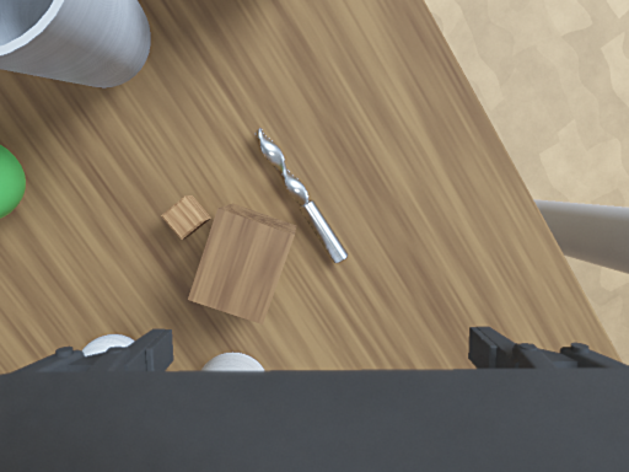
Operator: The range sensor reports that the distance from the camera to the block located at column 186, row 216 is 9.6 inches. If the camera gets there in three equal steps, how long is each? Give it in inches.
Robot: 3.2
